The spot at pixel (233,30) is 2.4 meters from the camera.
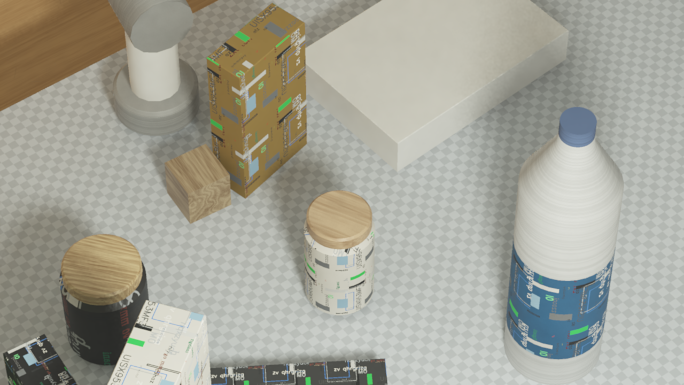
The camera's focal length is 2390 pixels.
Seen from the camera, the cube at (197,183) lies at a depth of 2.22 meters.
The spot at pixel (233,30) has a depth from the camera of 2.4 meters.
